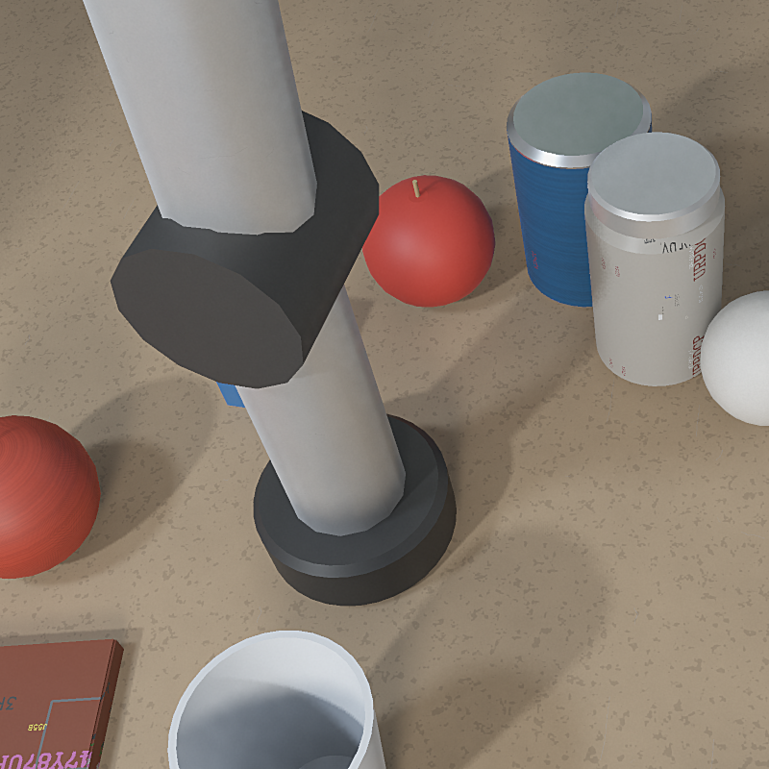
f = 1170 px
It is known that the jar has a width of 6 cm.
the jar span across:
6 cm
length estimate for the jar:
12.3 cm
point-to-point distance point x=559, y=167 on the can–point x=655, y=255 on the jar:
7.1 cm
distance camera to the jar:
50.7 cm
